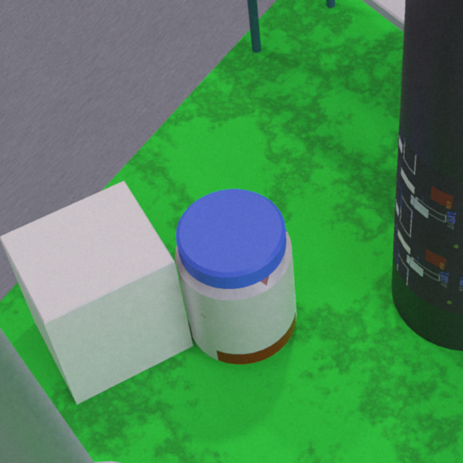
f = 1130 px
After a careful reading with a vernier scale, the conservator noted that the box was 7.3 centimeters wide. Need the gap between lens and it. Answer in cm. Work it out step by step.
Physical span = 7.3 cm (as stated)
Endpoints: (35, 322), (169, 254)
Apparent span = sqrt((169 - 35)^2 + (322 - 254)^2) = 150 px
Distance = focal length * physical span / apparent span = 1130 * 7.3 / 150 = 55.0 cm
